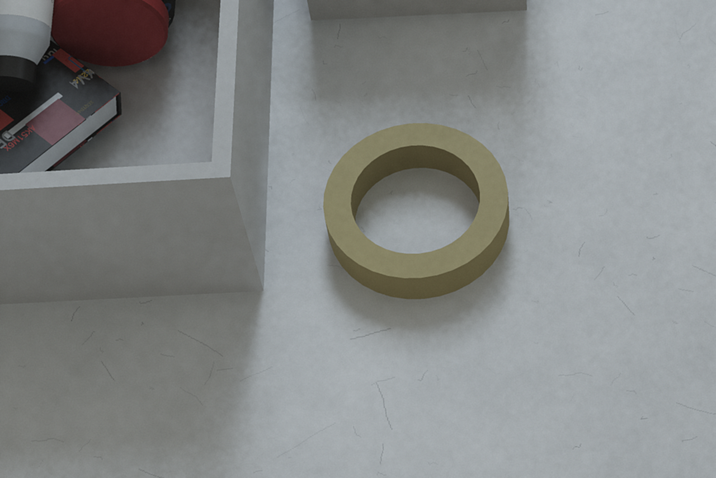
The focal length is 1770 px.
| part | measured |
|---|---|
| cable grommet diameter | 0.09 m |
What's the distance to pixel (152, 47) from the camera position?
approx. 1.117 m
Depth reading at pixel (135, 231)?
approx. 0.988 m
